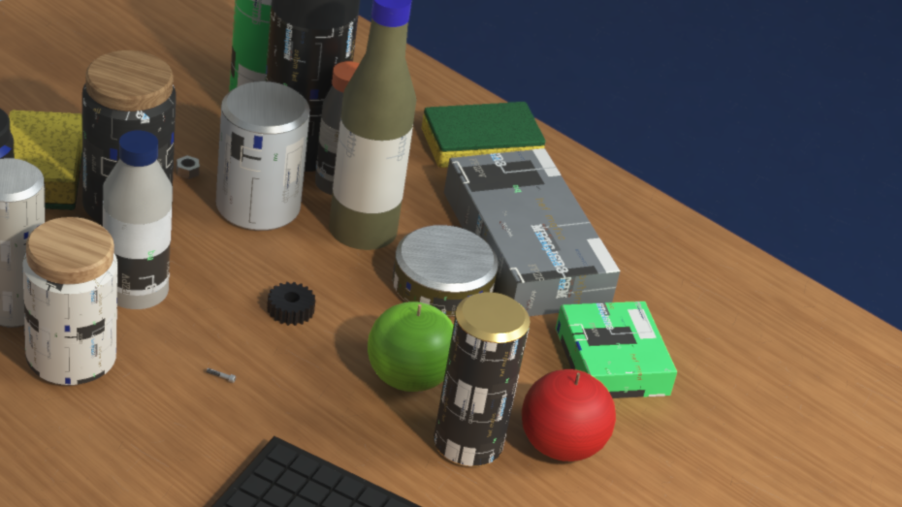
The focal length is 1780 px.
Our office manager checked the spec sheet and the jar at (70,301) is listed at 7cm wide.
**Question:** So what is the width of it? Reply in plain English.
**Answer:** 7cm

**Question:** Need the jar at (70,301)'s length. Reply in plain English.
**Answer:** It's 13cm long.

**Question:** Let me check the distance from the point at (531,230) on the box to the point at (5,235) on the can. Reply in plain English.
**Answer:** It comes to 46cm.

